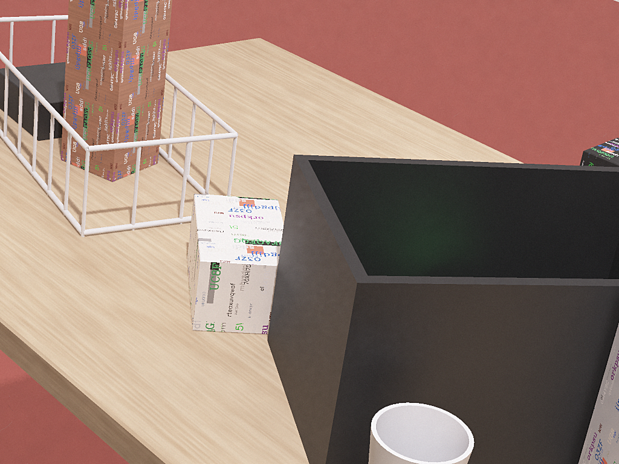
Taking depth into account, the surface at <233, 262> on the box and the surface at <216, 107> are 52.2 centimetres apart.
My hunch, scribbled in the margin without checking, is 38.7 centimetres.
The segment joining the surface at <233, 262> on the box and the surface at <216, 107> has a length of 52.2 centimetres.
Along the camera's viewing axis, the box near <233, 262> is 100.1 centimetres out.
